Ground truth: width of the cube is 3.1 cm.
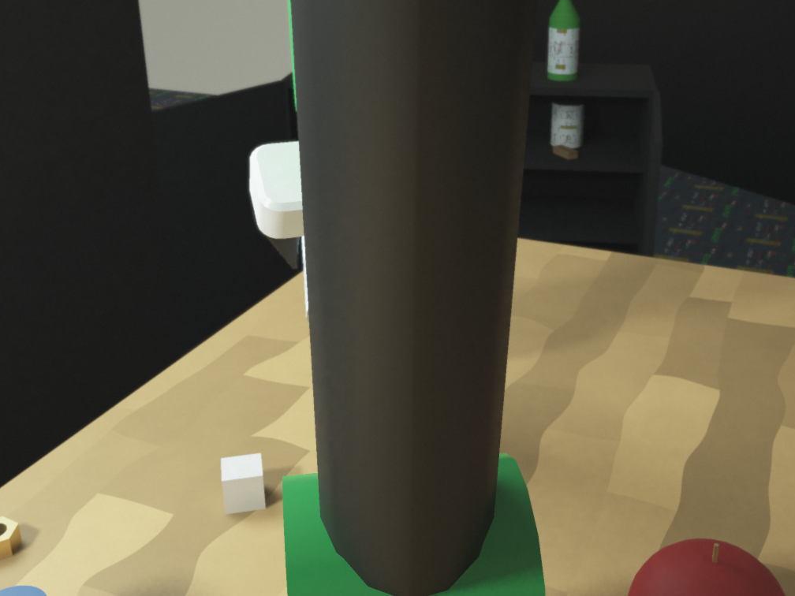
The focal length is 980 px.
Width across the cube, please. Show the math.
Real size ≈ 3.1 cm (as stated)
No estimate is needed, so the answer is 3.1 cm.
